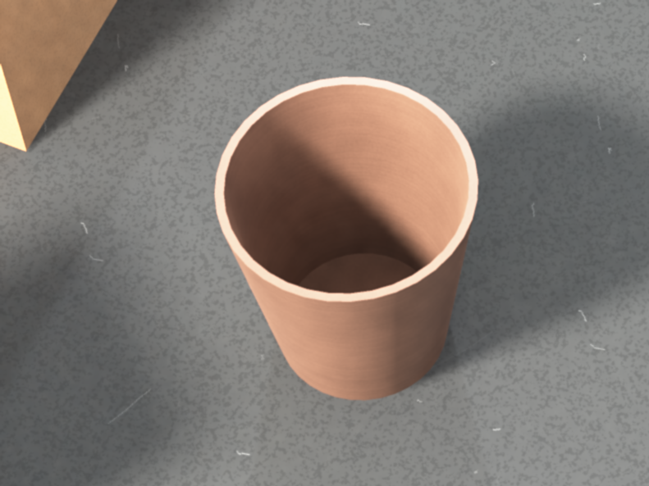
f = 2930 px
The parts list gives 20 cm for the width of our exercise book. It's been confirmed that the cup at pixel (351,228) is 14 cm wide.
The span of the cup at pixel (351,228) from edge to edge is 14 cm.
